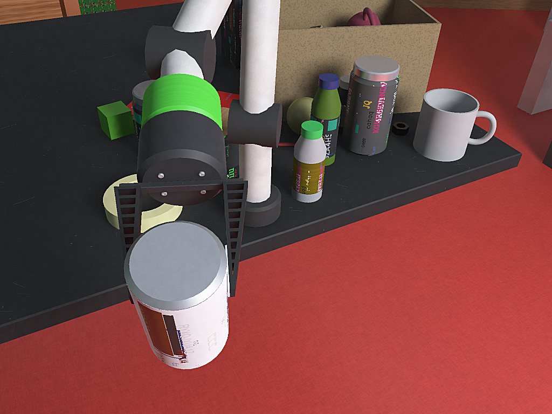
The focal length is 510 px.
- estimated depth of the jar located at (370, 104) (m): 0.792
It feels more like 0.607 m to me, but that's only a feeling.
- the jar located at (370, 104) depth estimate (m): 0.792
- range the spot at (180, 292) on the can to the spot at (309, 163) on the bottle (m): 0.426
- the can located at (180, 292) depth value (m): 0.314
